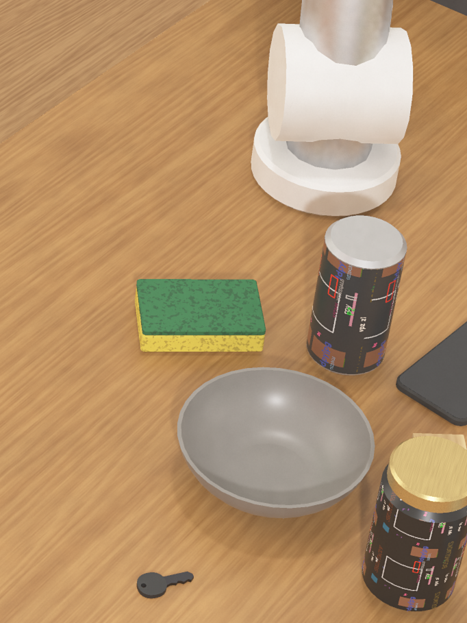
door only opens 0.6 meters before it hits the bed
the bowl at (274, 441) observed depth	1.5 meters.
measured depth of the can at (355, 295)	1.5 meters.
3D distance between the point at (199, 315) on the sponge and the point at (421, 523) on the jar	0.3 meters.
